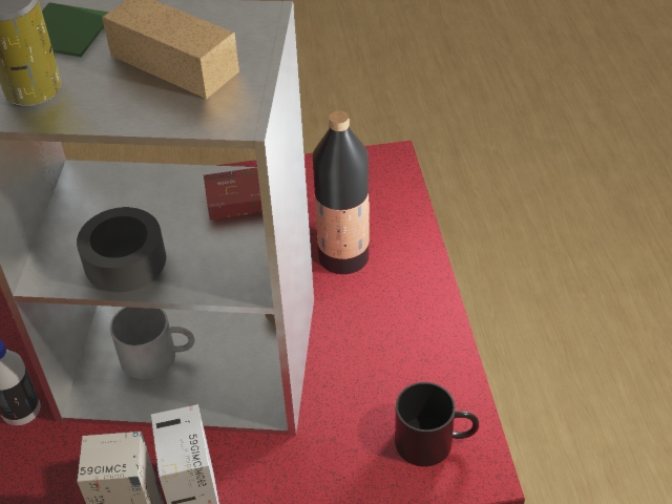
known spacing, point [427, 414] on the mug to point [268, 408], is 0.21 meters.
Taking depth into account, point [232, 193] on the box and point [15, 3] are 0.38 meters apart.
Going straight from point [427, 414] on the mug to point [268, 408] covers 0.21 meters.
